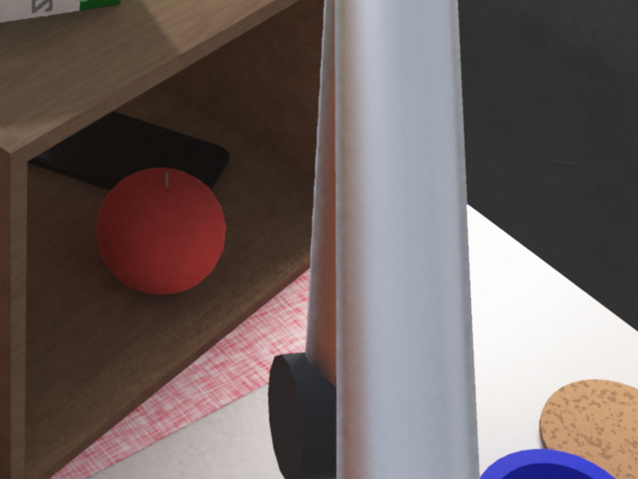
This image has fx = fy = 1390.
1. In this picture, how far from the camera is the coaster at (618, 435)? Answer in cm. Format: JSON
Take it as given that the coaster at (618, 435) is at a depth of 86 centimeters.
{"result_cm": 86}
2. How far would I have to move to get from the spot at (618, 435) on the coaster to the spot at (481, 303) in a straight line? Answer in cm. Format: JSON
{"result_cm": 13.3}
